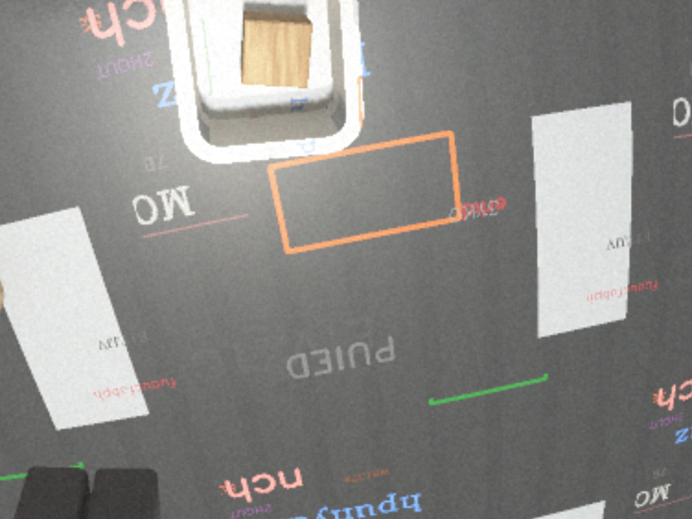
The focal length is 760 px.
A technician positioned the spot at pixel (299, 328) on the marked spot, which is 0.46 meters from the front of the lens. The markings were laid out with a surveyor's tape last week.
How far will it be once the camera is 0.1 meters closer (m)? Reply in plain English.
That comes to 0.36 meters.

